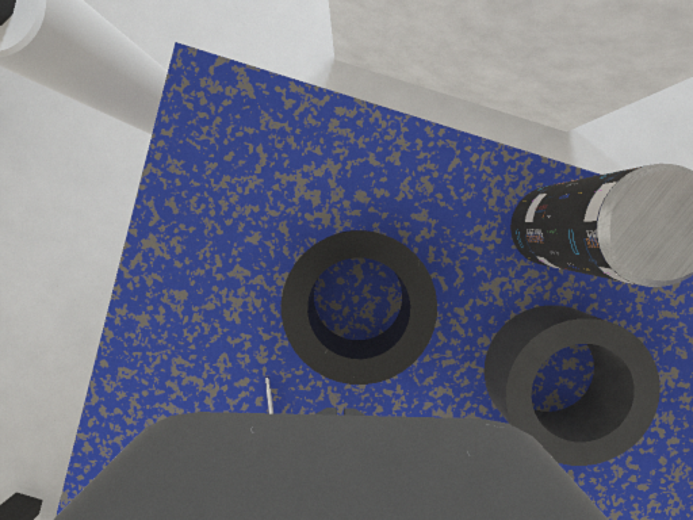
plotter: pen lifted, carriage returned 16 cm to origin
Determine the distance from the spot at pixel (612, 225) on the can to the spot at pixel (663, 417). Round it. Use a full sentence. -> A string stretched from the spot at pixel (612, 225) on the can to the spot at pixel (663, 417) would measure 25 cm.
